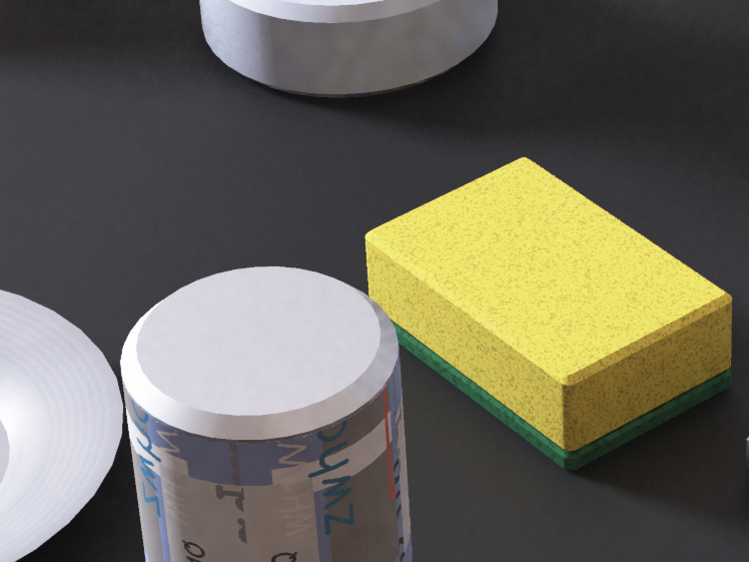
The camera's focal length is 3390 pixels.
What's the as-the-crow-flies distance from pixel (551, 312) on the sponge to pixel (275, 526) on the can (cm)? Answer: roughly 18.1 cm
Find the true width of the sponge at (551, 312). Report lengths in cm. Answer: roughly 6.8 cm
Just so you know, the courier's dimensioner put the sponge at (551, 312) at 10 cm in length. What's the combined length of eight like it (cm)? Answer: 80 cm
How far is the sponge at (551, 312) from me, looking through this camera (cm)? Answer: roughly 94.6 cm
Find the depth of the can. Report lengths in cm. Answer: roughly 79 cm
